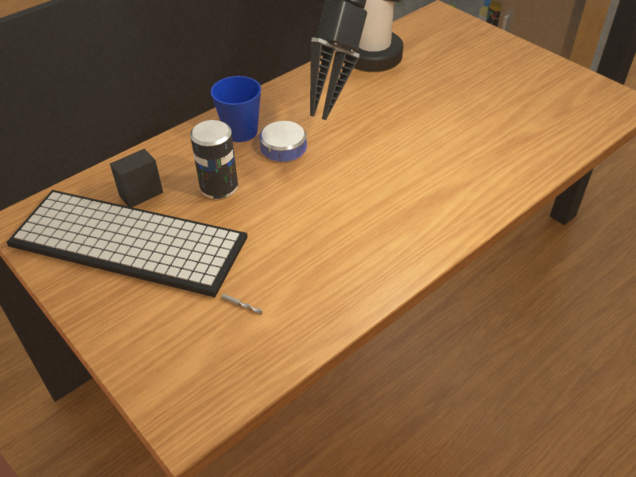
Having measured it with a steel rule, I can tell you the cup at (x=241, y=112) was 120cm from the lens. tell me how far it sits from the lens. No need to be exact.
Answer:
120cm
